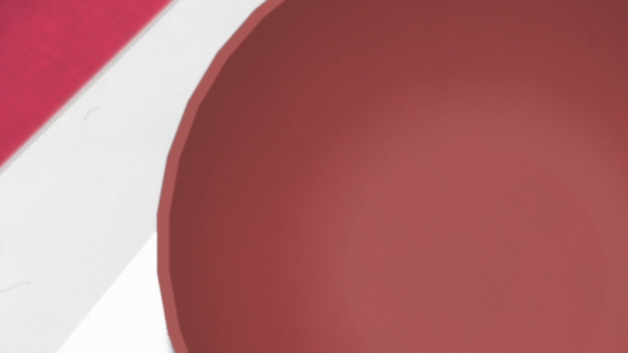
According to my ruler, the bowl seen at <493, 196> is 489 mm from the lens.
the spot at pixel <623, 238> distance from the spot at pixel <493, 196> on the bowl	36 mm
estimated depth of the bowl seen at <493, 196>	489 mm
